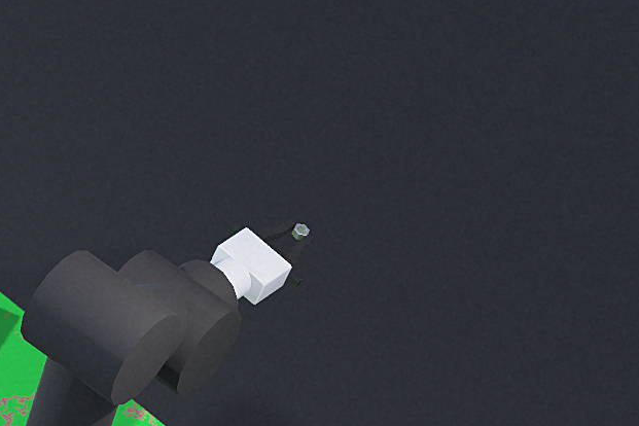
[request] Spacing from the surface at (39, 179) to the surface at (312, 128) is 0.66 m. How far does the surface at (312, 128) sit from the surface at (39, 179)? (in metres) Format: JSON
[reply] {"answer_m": 0.66}
